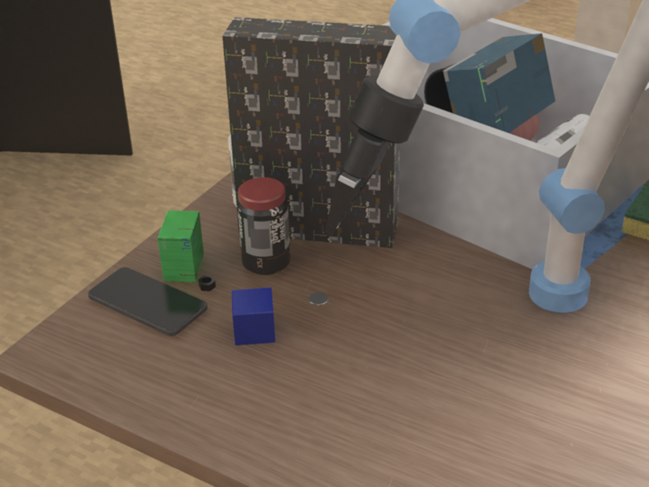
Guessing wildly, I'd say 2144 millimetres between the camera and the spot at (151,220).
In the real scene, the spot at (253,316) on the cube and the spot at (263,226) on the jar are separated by 135 millimetres, point to point.
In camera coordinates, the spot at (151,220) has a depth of 2984 millimetres.
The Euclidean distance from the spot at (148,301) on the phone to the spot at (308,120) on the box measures 296 millimetres.
